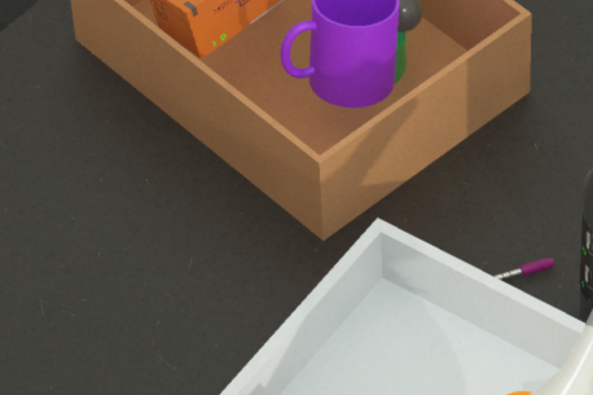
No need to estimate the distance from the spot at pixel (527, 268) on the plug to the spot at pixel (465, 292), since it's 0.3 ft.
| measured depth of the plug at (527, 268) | 10 ft. |
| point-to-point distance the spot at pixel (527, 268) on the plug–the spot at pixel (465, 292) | 0.3 ft. |
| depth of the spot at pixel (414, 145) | 10.3 ft. |
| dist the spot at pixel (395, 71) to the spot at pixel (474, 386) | 1.3 ft. |
